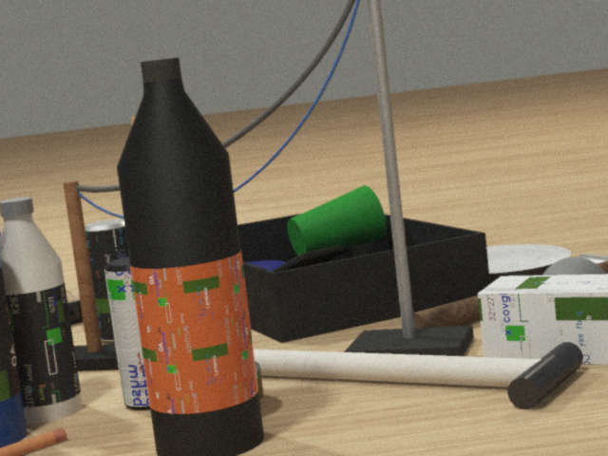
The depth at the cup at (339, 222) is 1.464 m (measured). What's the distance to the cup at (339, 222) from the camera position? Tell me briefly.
The range from the camera to the cup at (339, 222) is 1.464 m.

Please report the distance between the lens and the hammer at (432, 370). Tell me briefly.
The hammer at (432, 370) sits 1.035 m from the camera.

